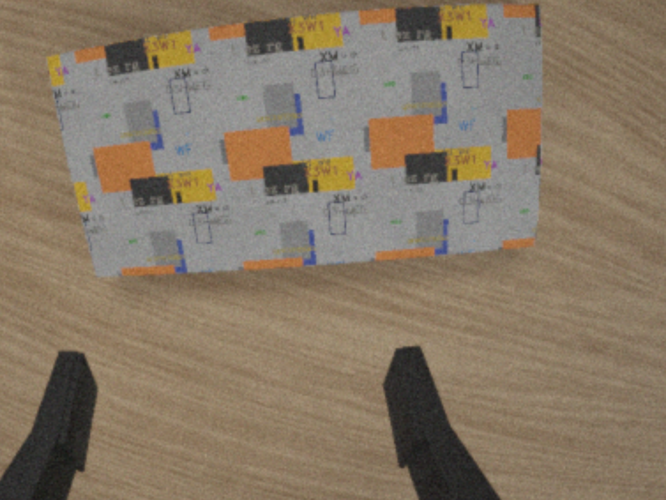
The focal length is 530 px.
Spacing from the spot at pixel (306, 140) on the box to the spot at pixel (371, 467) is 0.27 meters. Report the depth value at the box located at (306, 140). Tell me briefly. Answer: It's 0.25 meters away.
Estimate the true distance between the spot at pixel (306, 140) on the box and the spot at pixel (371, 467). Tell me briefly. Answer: Straight line: 0.27 meters.
